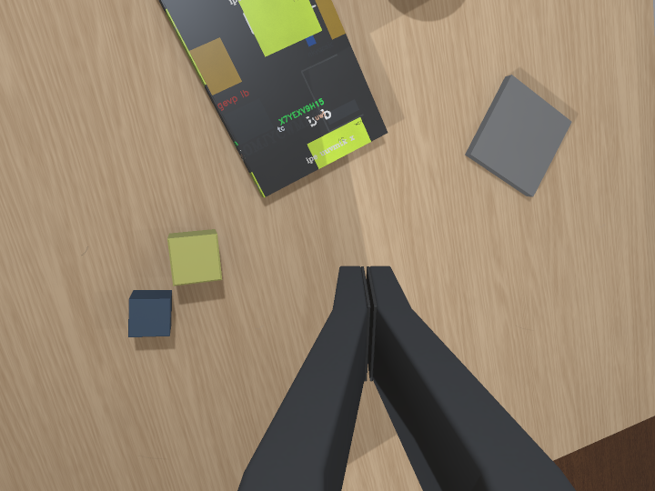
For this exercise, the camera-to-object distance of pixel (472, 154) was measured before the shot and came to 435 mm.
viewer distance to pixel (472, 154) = 435 mm
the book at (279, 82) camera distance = 369 mm
